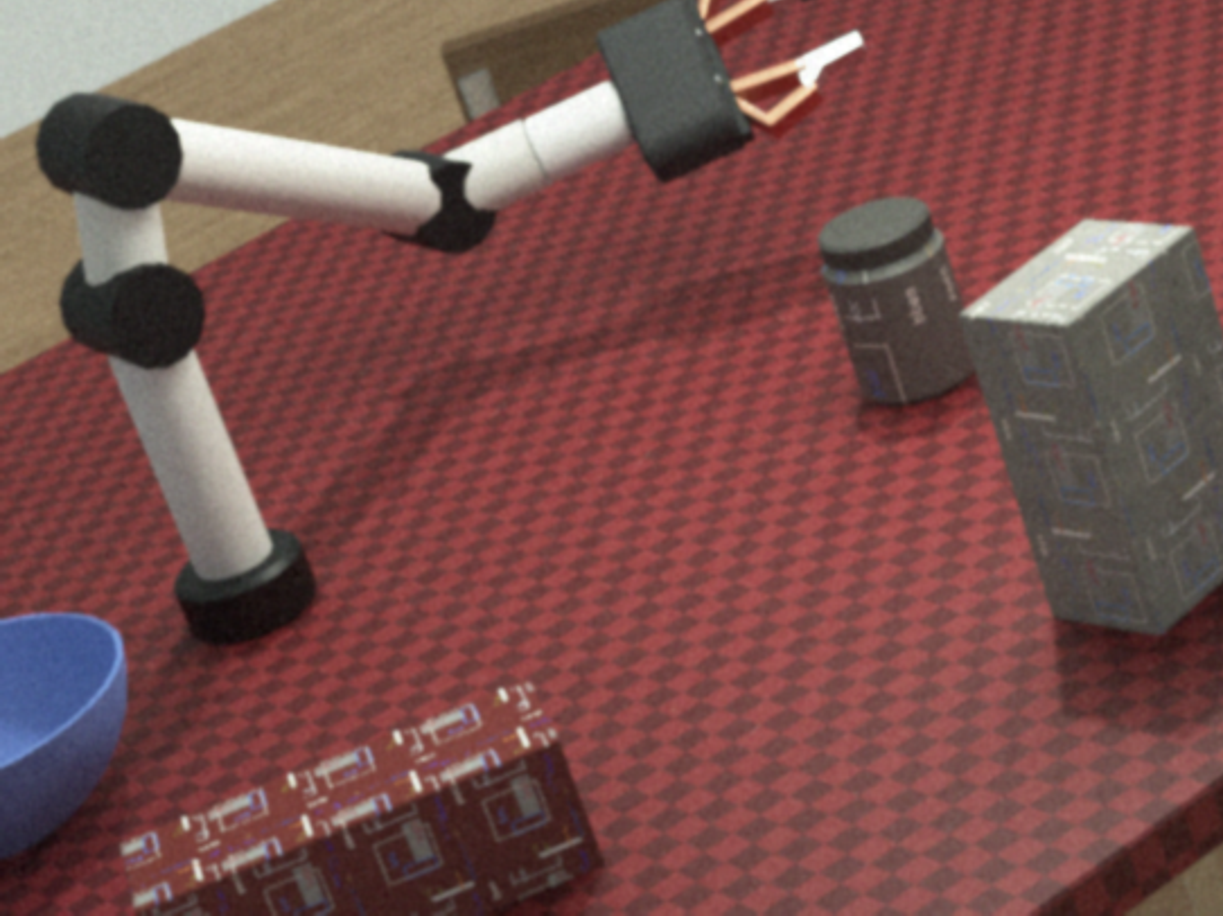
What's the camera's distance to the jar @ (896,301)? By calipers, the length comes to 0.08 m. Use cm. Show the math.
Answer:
Actual span ~ 8.0 cm (as stated)
Edge pixels: (866, 203), (929, 401)
Apparent span = sqrt((929 - 866)**2 + (401 - 203)**2) = 208 px
Focal length ~ 3760 px
Depth = focal length * actual span / apparent span = 3760 * 8.0 / 208 = 144.6 cm
